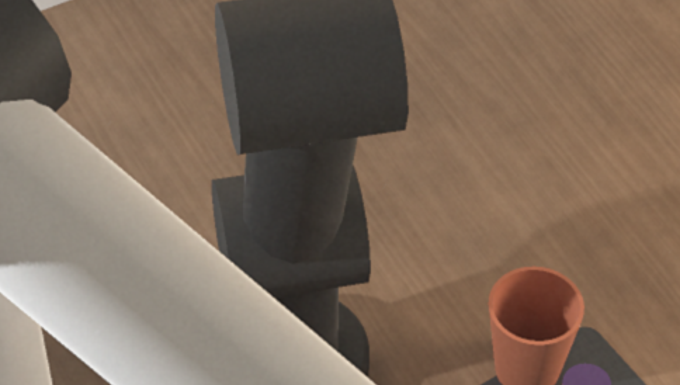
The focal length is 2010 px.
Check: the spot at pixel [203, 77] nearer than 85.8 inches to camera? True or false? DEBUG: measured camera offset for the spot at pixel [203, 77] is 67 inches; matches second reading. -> true
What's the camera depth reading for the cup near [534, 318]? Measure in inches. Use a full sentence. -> Measured from the camera, the cup near [534, 318] is 59.5 inches away.
